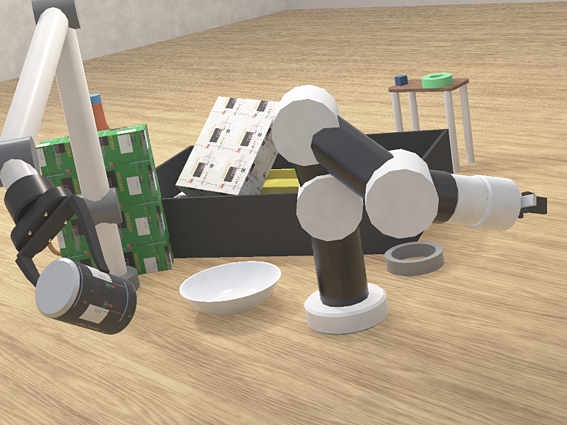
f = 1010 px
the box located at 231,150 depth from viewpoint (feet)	6.4
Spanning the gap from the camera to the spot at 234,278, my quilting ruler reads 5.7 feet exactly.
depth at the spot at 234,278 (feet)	5.7
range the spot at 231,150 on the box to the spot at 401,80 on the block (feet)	1.6
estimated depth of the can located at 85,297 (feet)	4
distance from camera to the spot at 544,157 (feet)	7.3
